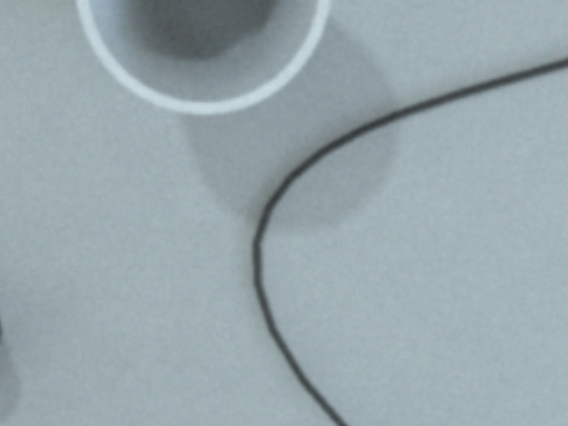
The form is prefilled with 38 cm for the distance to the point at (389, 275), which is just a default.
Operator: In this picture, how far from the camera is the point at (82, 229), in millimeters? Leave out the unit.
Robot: 291
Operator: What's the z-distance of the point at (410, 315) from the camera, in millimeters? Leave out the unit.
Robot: 305
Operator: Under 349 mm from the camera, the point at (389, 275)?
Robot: Yes.
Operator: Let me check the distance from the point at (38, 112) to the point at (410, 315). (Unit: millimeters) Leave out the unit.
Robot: 158
